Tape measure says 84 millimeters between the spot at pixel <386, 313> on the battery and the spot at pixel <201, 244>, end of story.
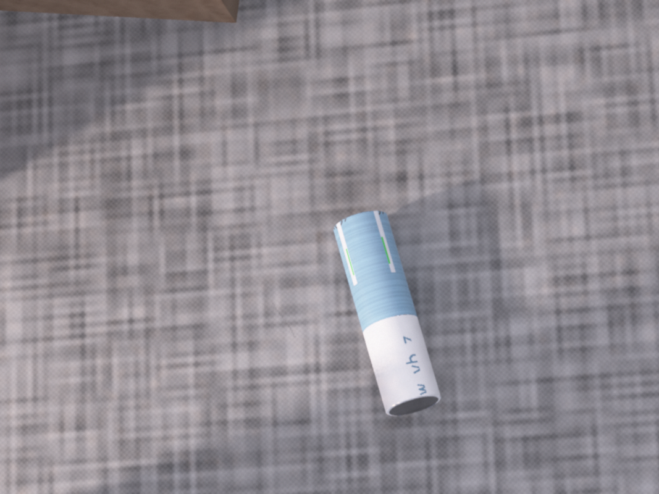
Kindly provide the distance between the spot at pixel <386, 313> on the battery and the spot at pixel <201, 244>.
84 millimeters.
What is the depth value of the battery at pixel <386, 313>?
Approx. 921 millimeters.
